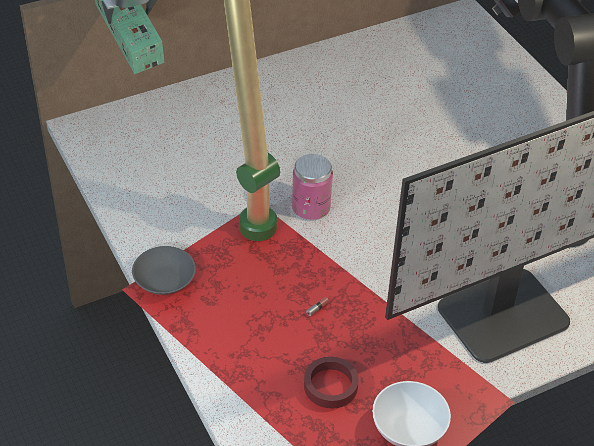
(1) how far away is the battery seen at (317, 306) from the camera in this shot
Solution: 2.28 meters
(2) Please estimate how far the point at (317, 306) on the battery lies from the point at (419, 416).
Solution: 0.31 meters
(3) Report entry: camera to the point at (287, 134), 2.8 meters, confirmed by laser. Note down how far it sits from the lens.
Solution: 2.8 meters
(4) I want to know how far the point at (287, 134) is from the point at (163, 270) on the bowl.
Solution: 0.51 meters
